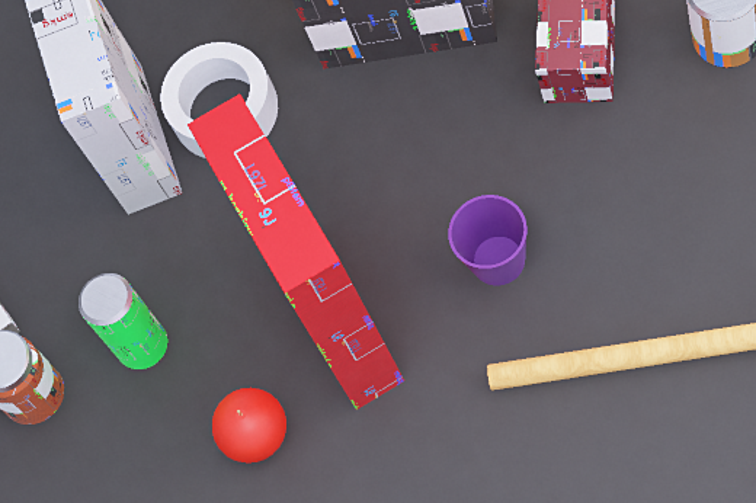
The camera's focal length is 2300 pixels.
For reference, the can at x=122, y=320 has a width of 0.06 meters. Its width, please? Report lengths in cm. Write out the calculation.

Real size = 6.0 cm (as stated)
There's nothing to calculate: the width is 6.0 cm.
